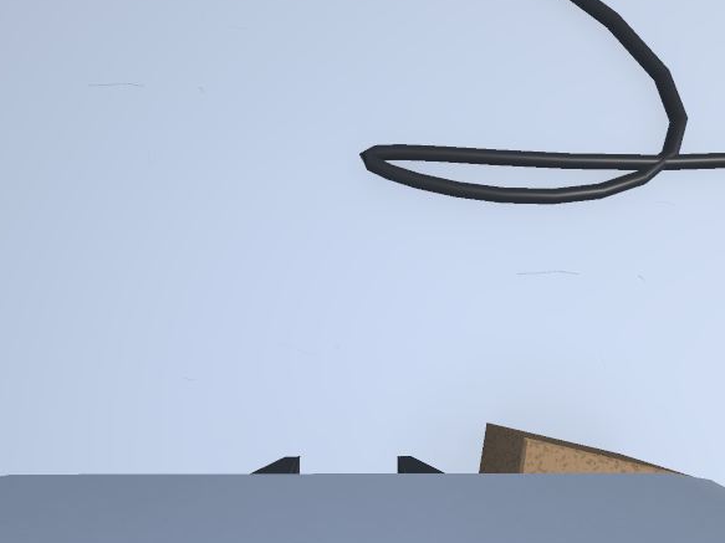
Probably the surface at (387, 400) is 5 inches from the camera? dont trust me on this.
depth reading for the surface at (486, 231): 7 inches
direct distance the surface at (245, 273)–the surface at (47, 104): 5 inches
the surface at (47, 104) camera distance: 7 inches
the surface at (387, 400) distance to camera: 6 inches
